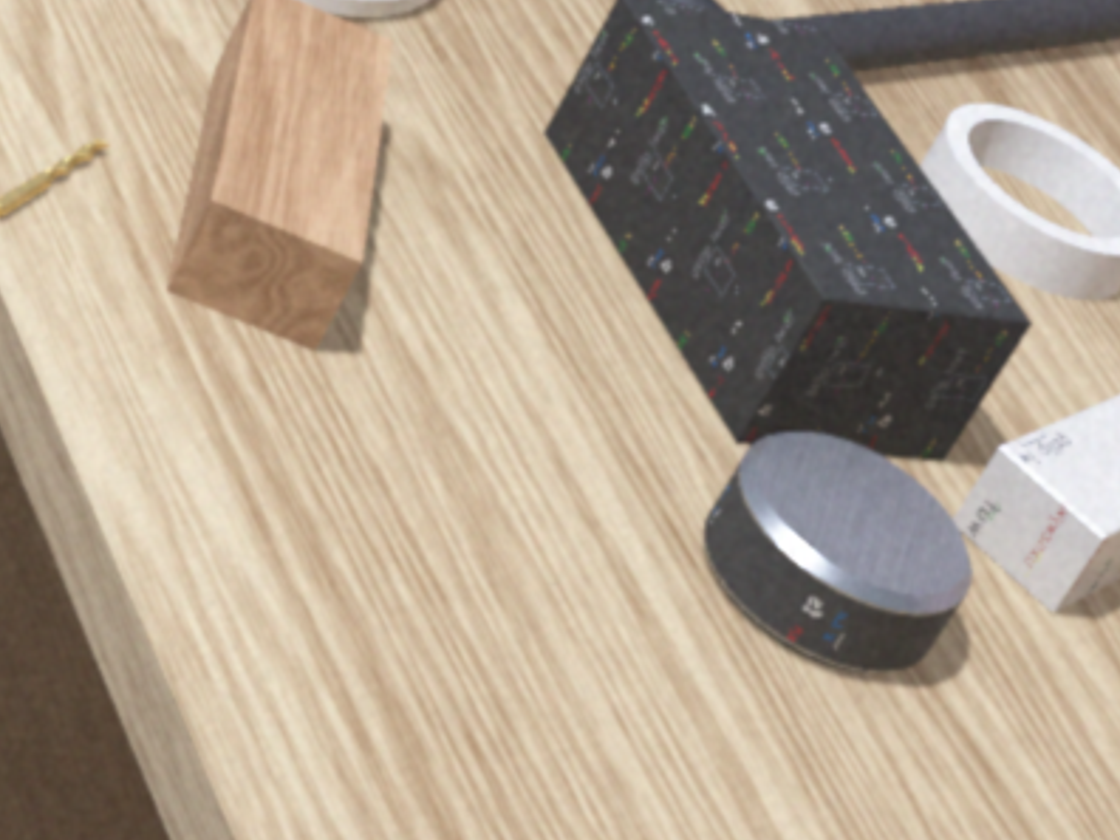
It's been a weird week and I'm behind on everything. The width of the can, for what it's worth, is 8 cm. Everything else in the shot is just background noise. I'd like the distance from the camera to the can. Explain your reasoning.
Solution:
Physical span = 8.0 cm (given)
Edges: (729, 482), (943, 625)
Apparent span = √((943 − 729)² + (625 − 482)²) = 257 px
Focal length ≈ 3830 px
Distance from the camera = focal length × physical span ÷ apparent span = 3830 × 8.0 ÷ 257 = 119.2 cm
